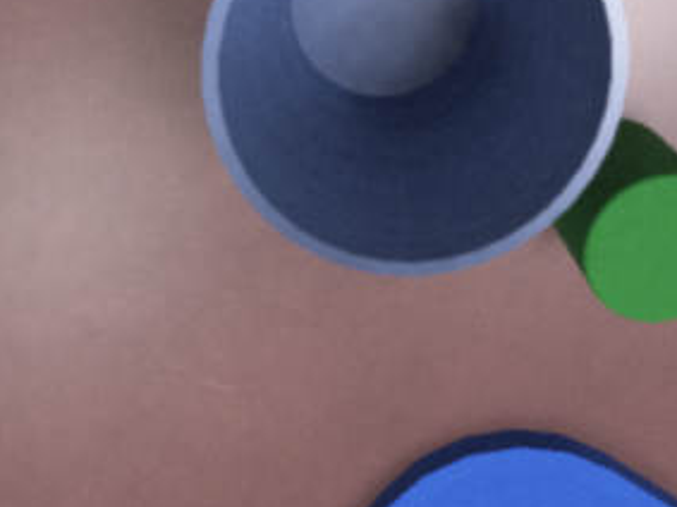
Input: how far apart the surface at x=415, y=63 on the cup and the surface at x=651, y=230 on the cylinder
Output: 8 centimetres.
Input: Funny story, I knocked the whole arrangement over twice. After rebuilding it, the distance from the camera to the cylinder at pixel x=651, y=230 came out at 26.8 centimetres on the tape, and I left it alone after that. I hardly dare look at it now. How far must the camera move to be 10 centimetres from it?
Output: 16.8 centimetres.
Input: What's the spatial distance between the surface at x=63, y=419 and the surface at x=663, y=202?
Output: 20.8 centimetres.
